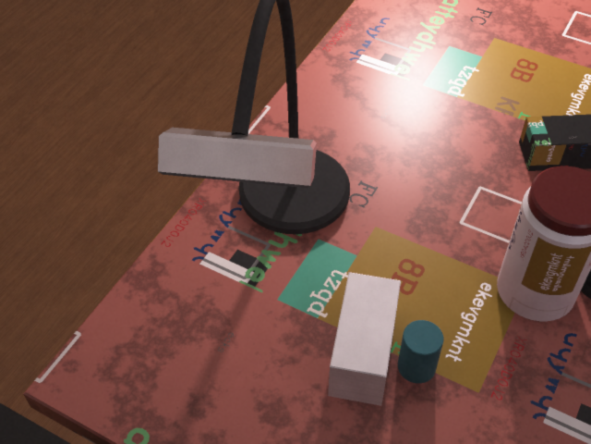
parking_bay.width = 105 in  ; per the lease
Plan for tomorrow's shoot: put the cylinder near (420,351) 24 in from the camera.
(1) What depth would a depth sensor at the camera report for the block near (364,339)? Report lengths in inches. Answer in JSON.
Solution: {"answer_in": 28}
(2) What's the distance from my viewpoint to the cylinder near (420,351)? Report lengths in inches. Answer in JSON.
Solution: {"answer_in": 27}
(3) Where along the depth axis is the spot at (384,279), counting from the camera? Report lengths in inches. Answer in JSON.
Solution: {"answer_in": 29}
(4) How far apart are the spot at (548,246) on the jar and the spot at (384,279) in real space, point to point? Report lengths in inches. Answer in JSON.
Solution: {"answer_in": 6}
